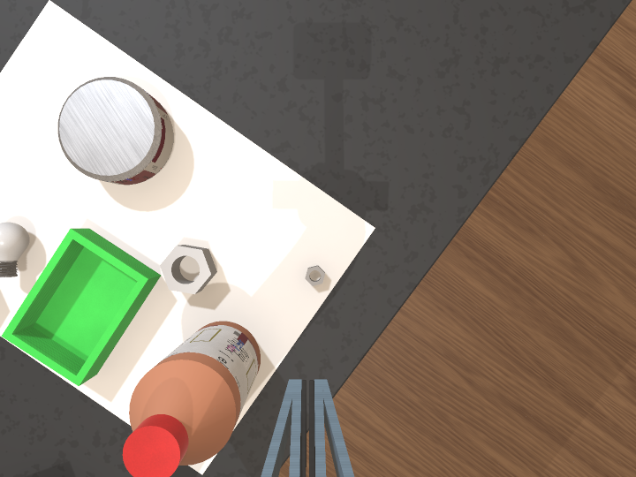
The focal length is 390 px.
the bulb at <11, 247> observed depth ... 33 cm
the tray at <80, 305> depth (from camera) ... 35.3 cm
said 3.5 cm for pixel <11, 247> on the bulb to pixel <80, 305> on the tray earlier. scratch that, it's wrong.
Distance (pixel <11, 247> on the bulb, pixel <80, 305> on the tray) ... 7.2 cm
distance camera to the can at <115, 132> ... 31.7 cm
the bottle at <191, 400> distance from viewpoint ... 23 cm
